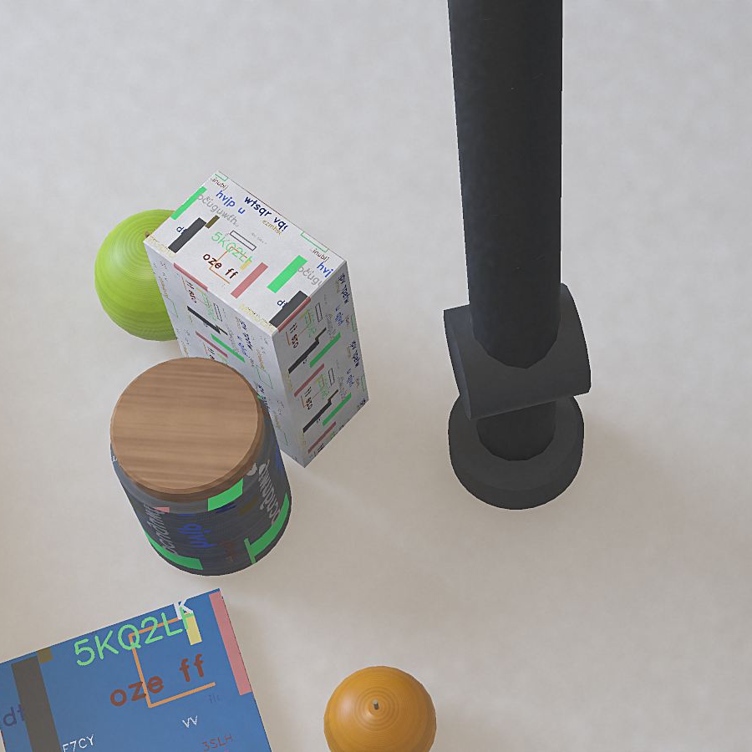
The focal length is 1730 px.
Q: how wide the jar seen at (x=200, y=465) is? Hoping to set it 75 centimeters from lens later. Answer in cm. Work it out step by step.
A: Distance from the camera ≈ 91.3 cm
Opposite edges: (130, 500), (274, 431)
Apparent size = sqrt((274 - 130)^2 + (500 - 431)^2) = 160 px
True size = distance from the camera * apparent size / focal length = 91.3 * 160 / 1730 = 8.4 cm
